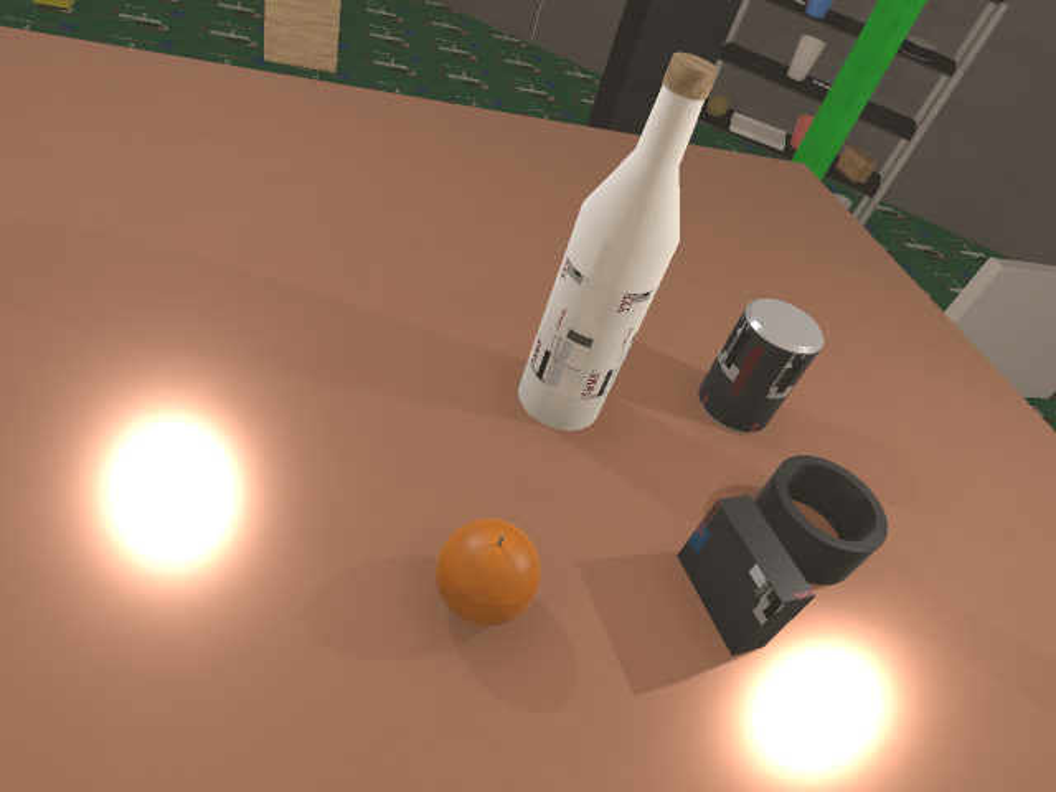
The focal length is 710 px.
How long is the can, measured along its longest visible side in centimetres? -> 12.4 centimeters
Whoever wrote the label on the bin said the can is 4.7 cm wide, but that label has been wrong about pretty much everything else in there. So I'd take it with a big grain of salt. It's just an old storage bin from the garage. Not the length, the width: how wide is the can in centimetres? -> 6.9 centimeters
